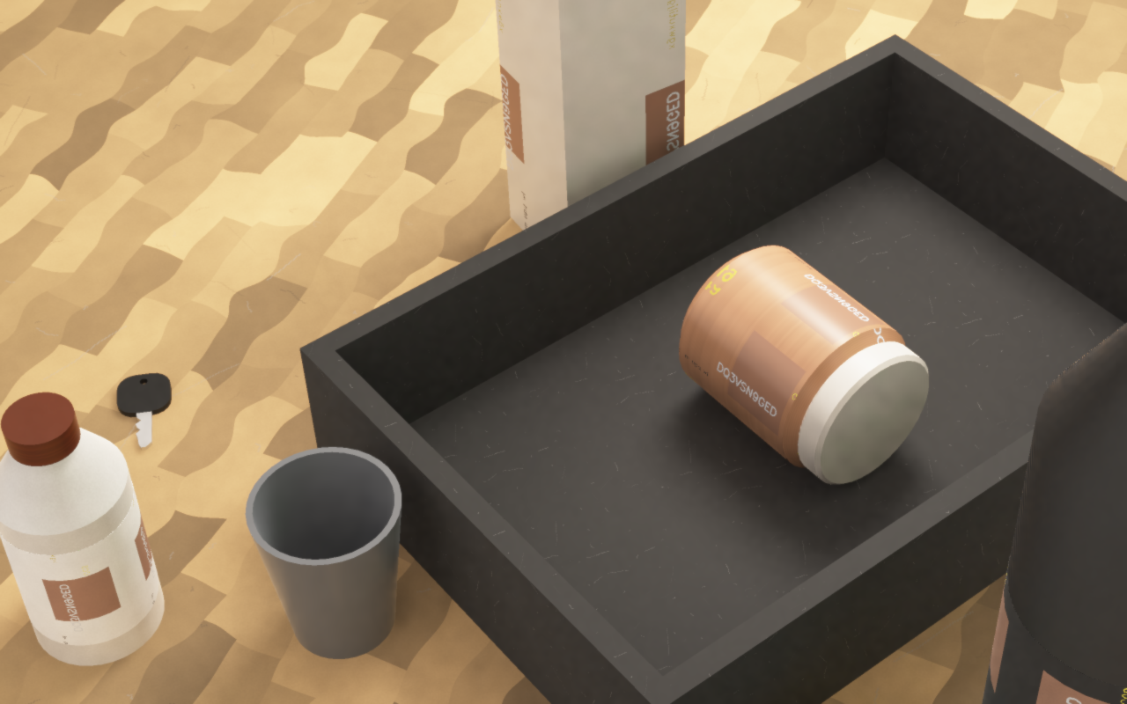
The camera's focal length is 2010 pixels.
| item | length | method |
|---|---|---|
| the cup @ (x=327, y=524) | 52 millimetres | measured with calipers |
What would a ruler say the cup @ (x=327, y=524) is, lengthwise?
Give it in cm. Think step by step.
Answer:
Physical size = 5.2 cm, as given
No estimate is needed, so the answer is 5.2 cm.
